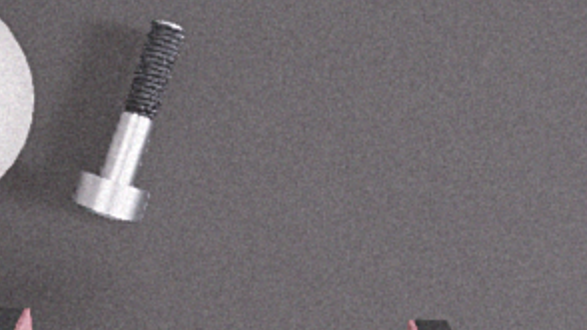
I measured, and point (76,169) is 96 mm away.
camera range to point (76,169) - 96 mm
